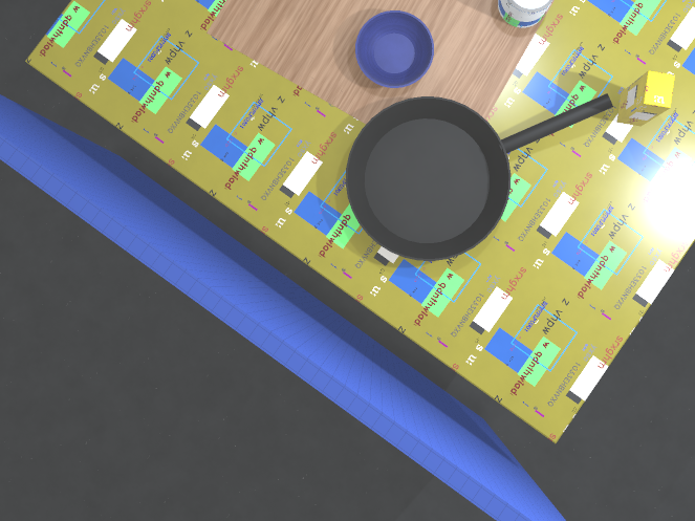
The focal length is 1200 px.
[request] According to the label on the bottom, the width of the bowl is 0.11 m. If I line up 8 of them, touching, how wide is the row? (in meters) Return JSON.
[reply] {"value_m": 0.88}
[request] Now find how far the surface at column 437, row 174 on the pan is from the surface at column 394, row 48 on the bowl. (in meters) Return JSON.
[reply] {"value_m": 0.19}
